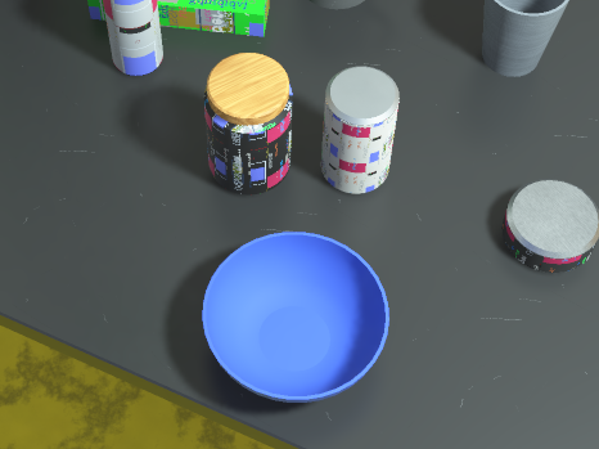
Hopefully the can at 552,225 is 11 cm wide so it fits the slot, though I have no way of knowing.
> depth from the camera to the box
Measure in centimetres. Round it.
127 cm
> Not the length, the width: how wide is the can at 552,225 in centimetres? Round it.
8 cm
